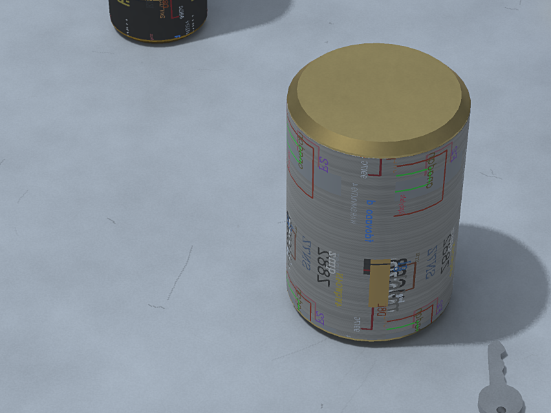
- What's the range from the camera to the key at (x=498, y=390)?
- approximately 647 millimetres
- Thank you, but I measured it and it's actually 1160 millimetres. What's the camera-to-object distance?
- 1160 millimetres
